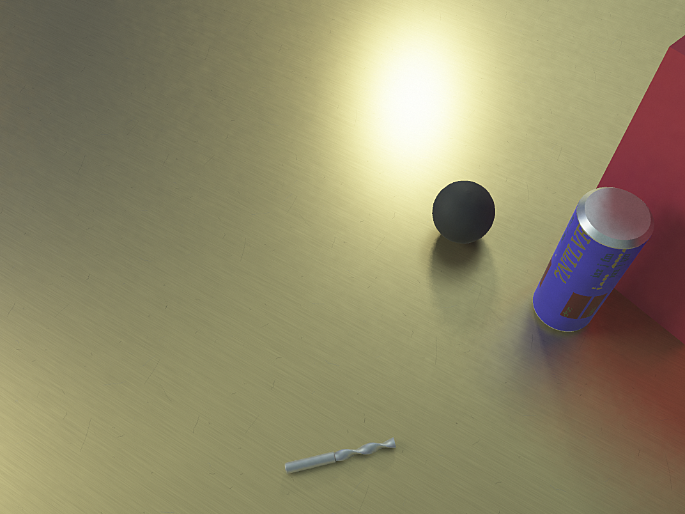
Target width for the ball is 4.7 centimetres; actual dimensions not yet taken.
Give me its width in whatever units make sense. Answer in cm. 5.5
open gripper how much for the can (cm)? 5.1
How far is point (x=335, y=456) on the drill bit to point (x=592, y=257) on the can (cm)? 23.6
